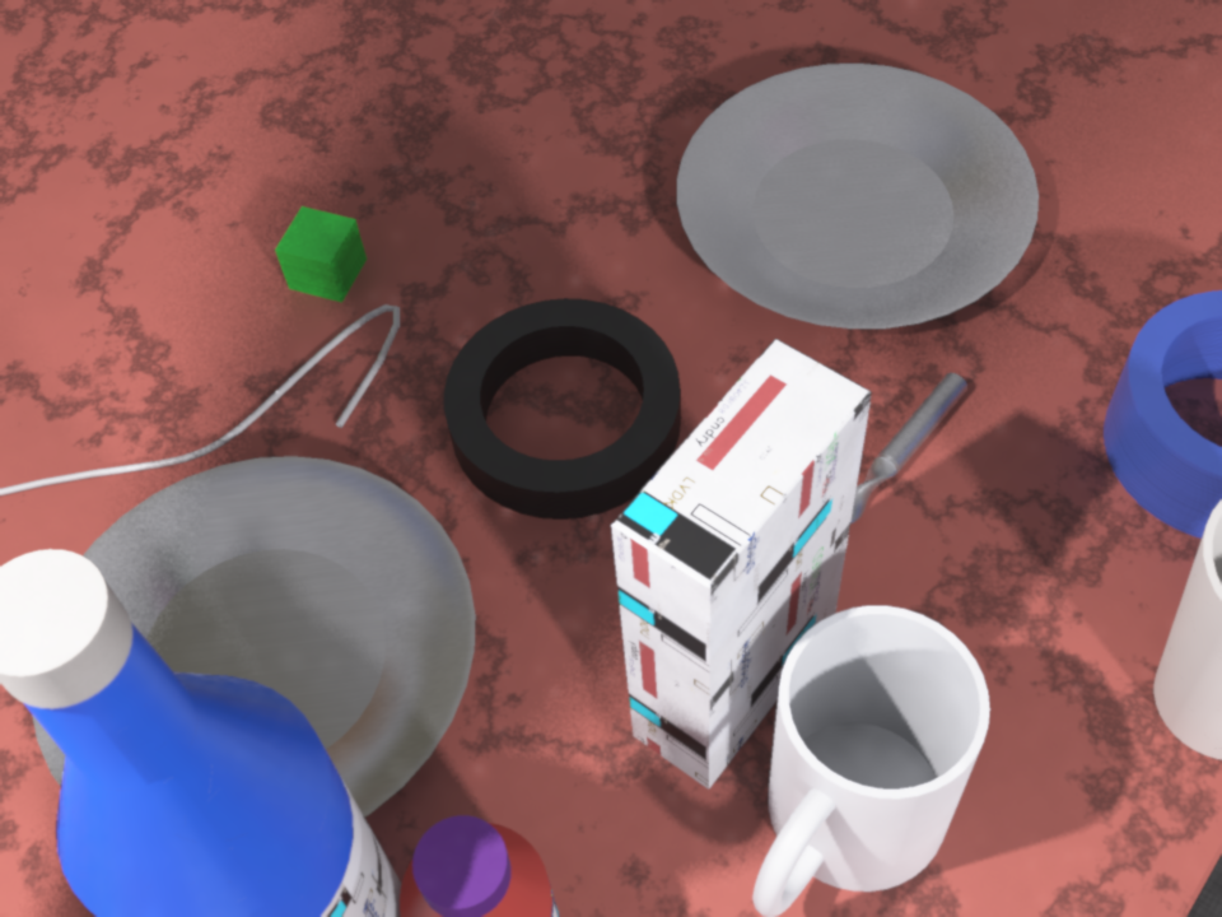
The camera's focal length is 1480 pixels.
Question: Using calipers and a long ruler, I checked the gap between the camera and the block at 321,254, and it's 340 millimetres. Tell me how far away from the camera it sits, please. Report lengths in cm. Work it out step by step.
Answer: Distance ≈ 34.0 cm (given)
So the depth is 34.0 cm.
